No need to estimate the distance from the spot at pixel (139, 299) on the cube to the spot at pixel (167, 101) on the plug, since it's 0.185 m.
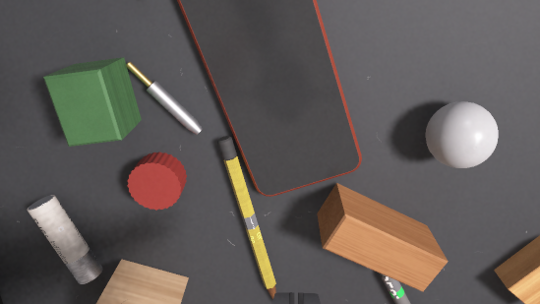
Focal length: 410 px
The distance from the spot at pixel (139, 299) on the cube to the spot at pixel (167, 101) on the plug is 0.185 m.
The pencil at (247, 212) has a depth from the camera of 0.383 m.
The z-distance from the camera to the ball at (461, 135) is 0.307 m.
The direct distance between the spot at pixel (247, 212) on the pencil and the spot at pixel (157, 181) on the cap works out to 0.085 m.
